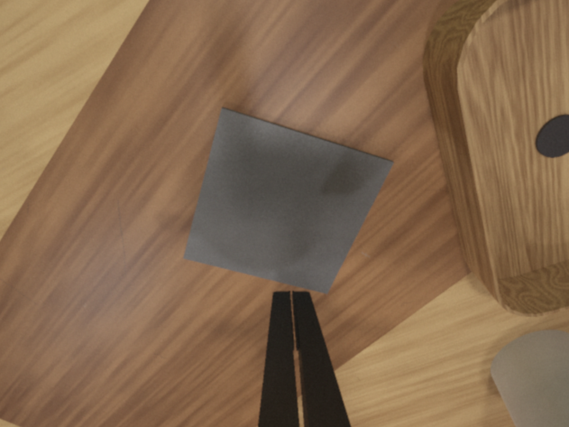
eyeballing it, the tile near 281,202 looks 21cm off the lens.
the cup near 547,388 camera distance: 21.4cm
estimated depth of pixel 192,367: 24.6cm
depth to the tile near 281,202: 18.5cm
